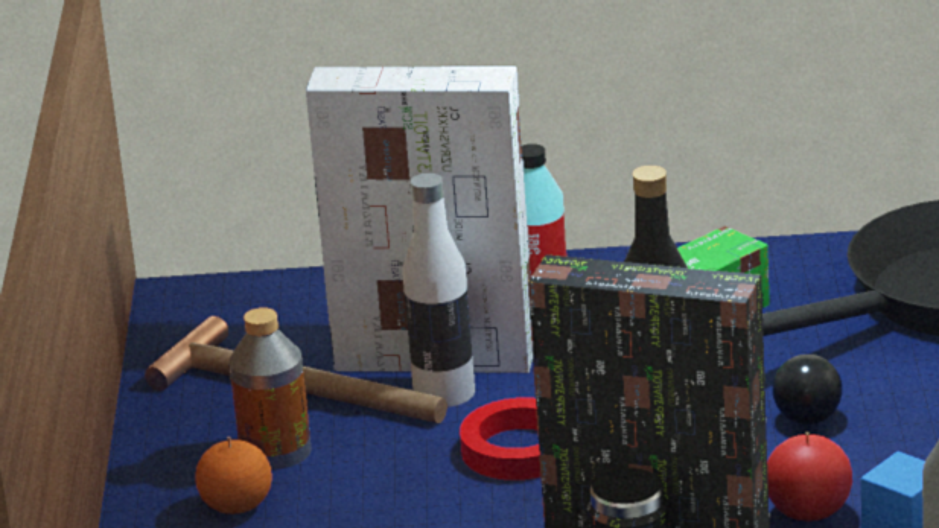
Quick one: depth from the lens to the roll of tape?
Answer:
3.23 m.
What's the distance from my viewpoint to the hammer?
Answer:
Around 3.38 m.
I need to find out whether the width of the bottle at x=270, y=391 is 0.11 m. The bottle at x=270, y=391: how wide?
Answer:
Maybe 0.07 m.
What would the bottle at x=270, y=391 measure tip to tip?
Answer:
Around 0.16 m long.
